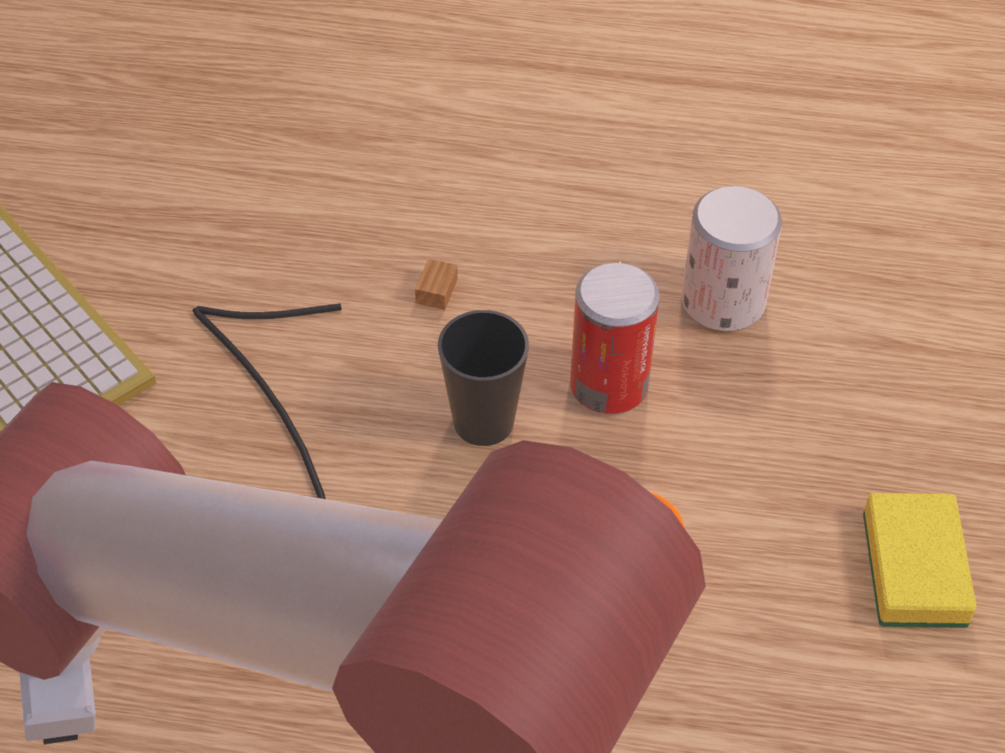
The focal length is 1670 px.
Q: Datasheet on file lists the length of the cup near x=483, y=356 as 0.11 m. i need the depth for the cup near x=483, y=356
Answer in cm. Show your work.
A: Actual size: about 11.0 cm (as stated)
Edge pixels: (464, 440), (490, 310)
Size in the image = sqrt((490 - 464)^2 + (440 - 310)^2) = 133 px
Distance from the camera = focal length * actual size / size in the image = 1670 * 11.0 / 133 = 138.1 cm
